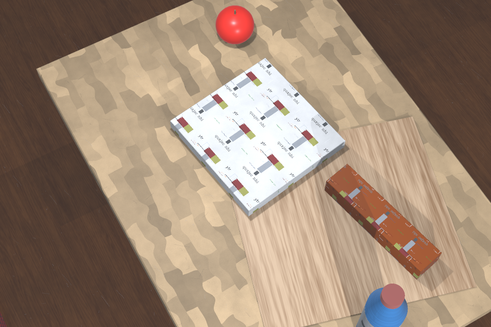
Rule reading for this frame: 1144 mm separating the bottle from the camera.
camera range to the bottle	1144 mm.
